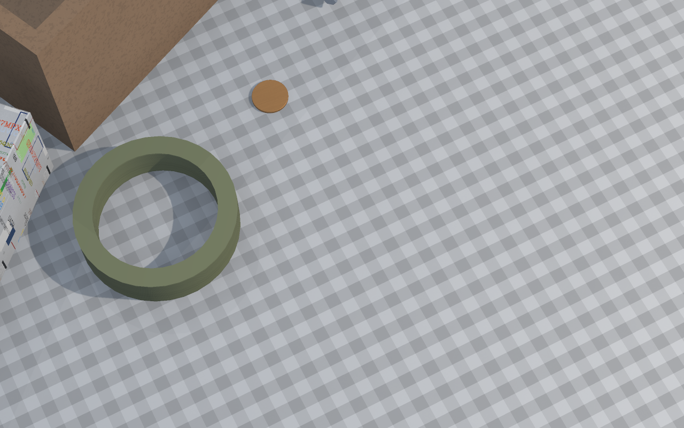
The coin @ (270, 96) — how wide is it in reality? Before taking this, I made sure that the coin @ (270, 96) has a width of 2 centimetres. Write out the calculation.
Physical span ≈ 2.0 cm (as stated)
No estimate is needed, so the answer is 2.0 cm.
